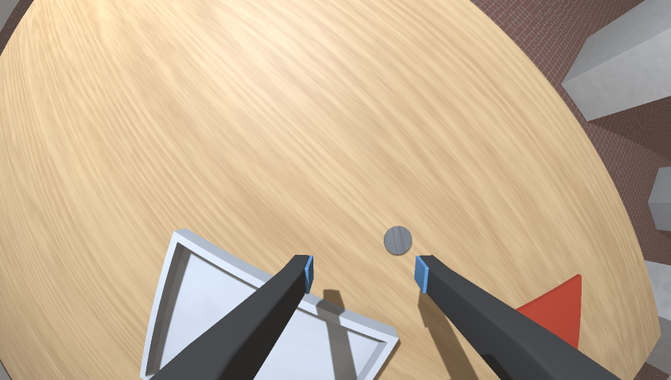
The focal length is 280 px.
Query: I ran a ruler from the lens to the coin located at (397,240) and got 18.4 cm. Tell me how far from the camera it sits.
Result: The stated value is 18.4 cm.
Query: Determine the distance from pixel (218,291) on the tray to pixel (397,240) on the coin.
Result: Straight line: 13.4 cm.
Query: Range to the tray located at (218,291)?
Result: That's 18.4 cm.
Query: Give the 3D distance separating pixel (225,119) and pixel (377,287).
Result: It comes to 16.2 cm.
